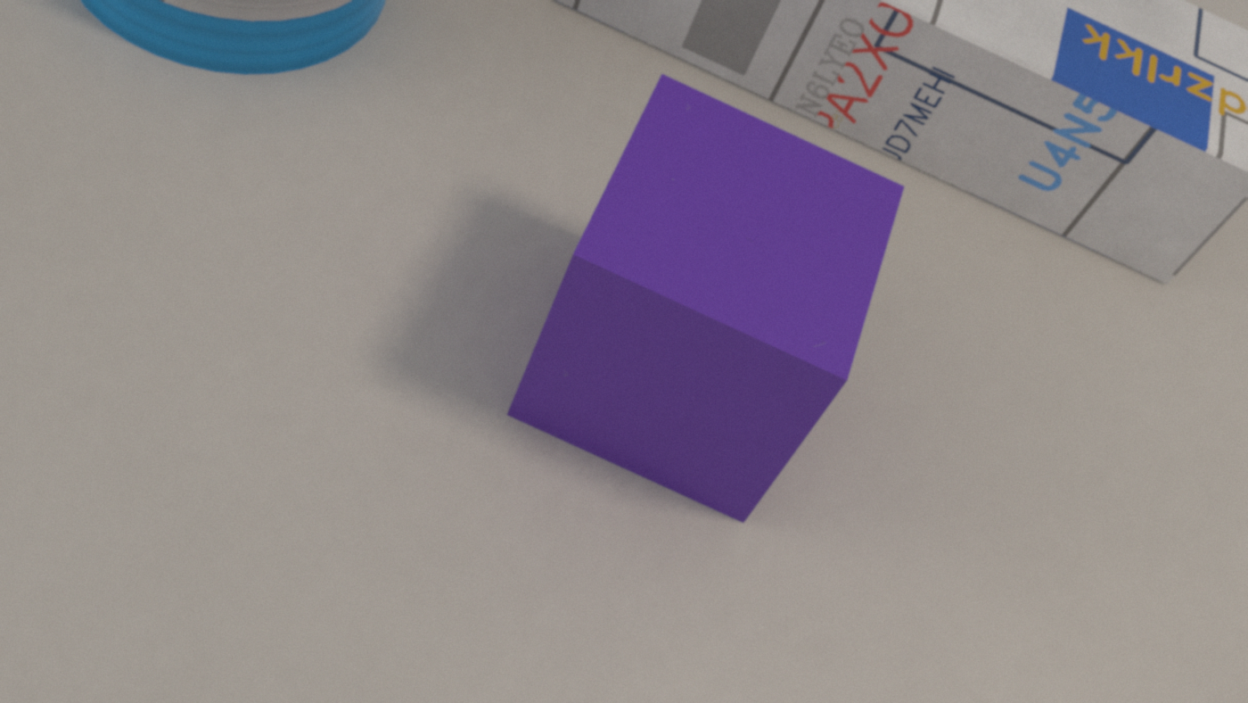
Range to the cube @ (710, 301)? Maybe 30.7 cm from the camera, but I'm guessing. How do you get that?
Real size ~ 4.8 cm
Endpoints: (579, 242), (850, 367)
Size in pixels = sqrt((850 - 579)**2 + (367 - 242)**2) = 298 px
Focal length ~ 1480 px
Distance = focal length * real size / size in pixels = 1480 * 4.8 / 298 = 23.8 cm
